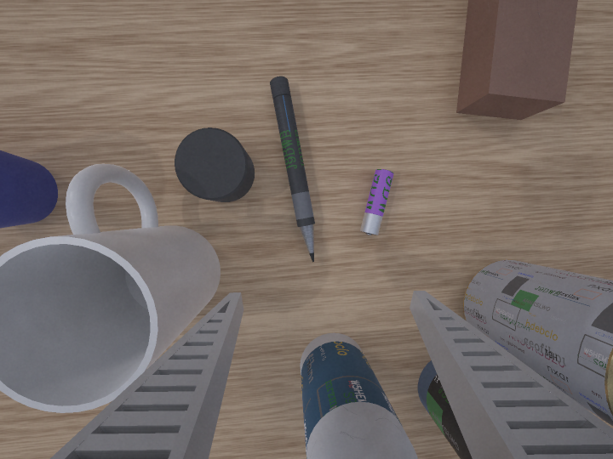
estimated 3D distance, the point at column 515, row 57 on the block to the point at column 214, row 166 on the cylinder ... 21.5cm
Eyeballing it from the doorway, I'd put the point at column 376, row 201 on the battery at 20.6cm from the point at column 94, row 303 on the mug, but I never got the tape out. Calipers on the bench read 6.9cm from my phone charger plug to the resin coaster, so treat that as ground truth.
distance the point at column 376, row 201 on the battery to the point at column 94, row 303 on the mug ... 20.2cm
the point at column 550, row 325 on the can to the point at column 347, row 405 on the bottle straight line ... 12.2cm
